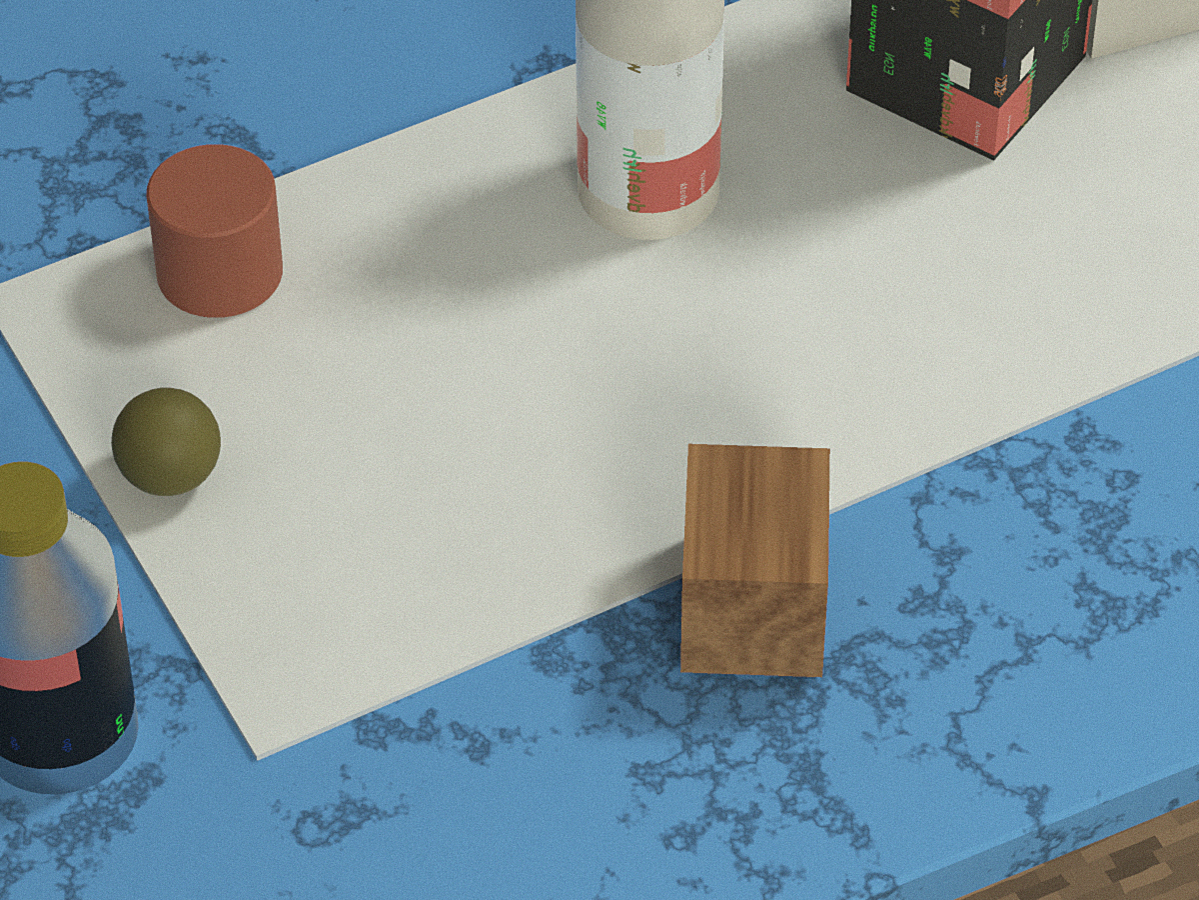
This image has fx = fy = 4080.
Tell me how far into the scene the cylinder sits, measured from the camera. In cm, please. About 152 cm.
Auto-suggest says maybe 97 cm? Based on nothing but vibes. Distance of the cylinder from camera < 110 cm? No.
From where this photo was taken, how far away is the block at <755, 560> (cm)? About 141 cm.
